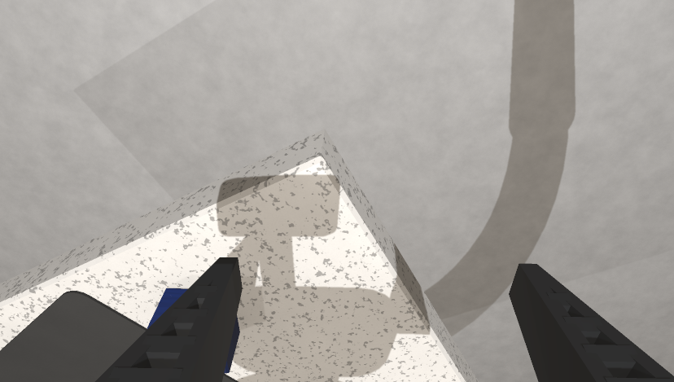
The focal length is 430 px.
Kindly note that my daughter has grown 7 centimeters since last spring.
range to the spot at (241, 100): 108 centimeters.
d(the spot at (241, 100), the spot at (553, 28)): 75 centimeters.
